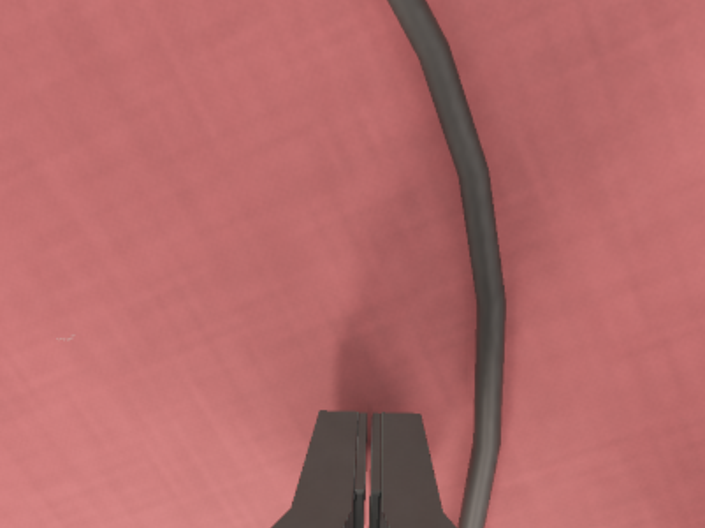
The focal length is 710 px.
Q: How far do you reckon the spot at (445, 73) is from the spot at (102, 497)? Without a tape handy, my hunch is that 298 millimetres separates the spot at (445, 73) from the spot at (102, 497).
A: 117 millimetres.
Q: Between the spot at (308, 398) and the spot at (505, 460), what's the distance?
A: 42 millimetres.
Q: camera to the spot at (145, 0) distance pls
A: 119 millimetres.
